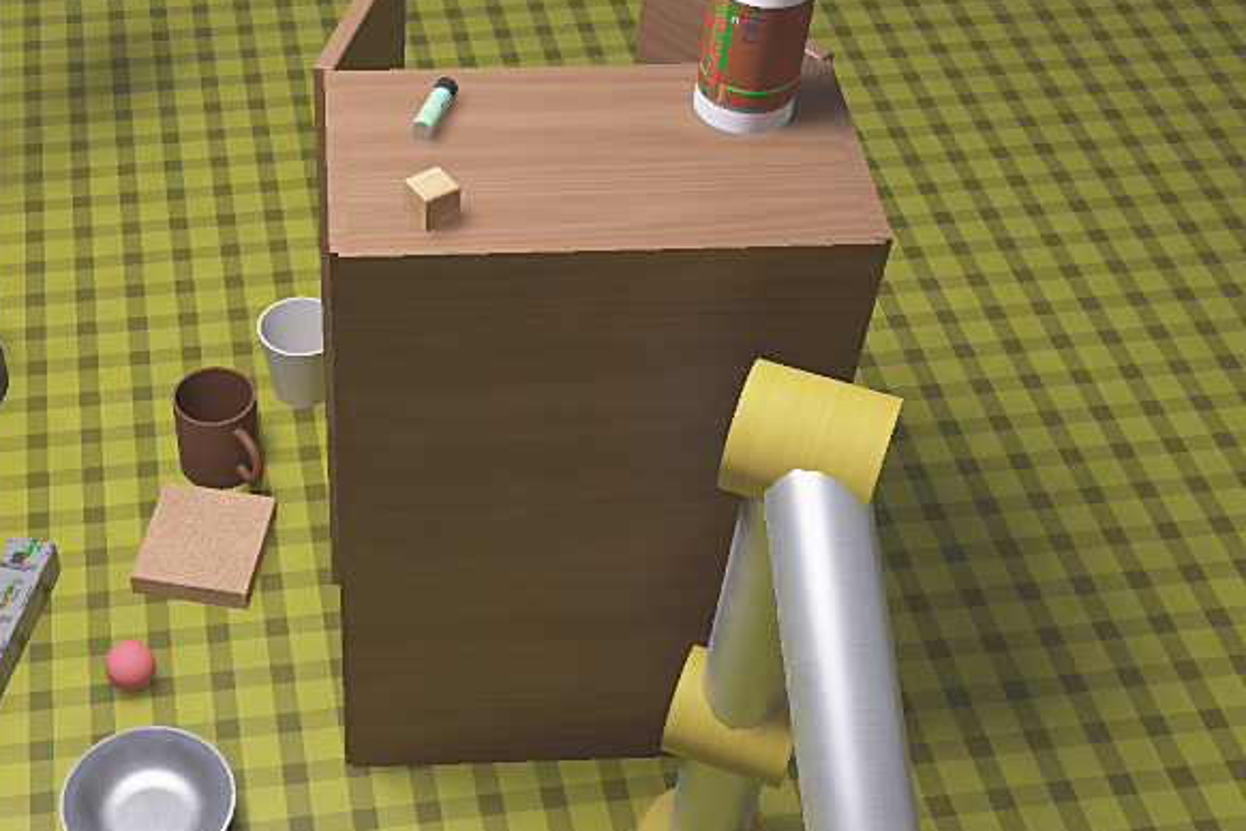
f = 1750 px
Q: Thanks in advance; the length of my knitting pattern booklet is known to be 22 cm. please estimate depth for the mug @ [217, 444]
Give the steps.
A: True size ≈ 11.5 cm
Edge pixels: (210, 367), (225, 490)
Apparent size = sqrt((225 - 210)^2 + (490 - 367)^2) = 124 px
Distance = focal length * true size / apparent size = 1750 * 11.5 / 124 = 162.3 cm
